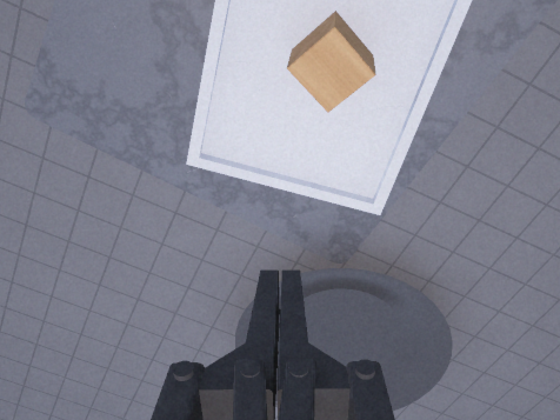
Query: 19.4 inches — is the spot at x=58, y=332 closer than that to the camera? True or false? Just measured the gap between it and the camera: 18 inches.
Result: True.
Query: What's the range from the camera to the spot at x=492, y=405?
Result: 18 inches.
